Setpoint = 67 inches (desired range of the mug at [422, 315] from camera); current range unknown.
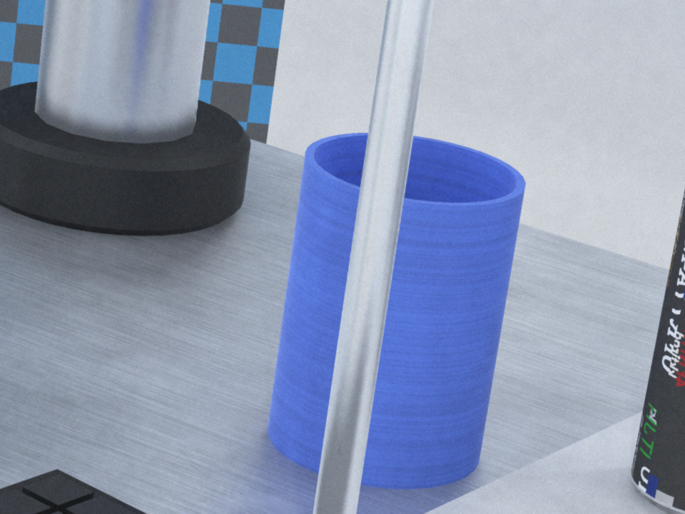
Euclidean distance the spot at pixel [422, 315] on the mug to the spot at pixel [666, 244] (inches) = 20.2
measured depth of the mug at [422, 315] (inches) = 33.9
